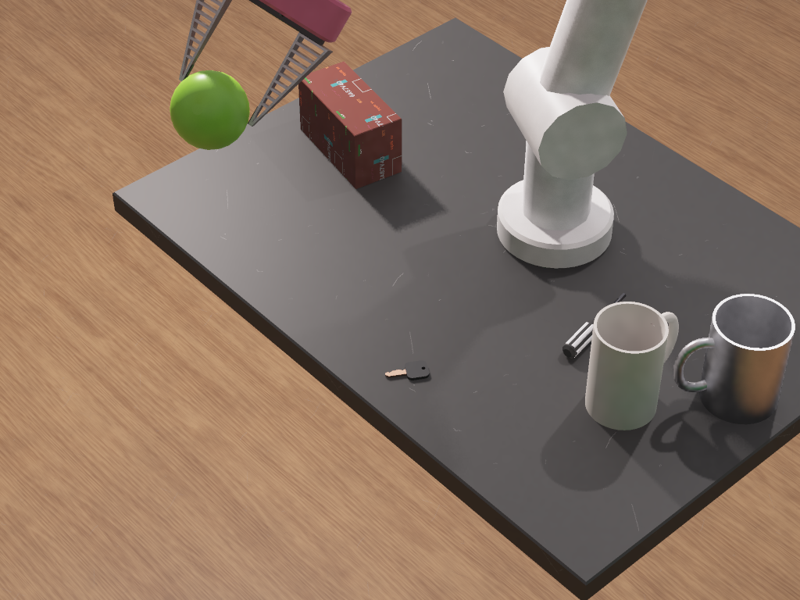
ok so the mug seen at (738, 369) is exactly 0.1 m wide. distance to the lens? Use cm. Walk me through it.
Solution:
Physical size = 10.0 cm (your figure)
Endpoints: (706, 408), (785, 307)
Size in the image = √((785 - 706)² + (408 - 307)²) = 128 px
Focal length ≈ 1670 px
Distance from the camera = focal length · physical size / size in the image = 1670 · 10.0 / 128 = 130.5 cm
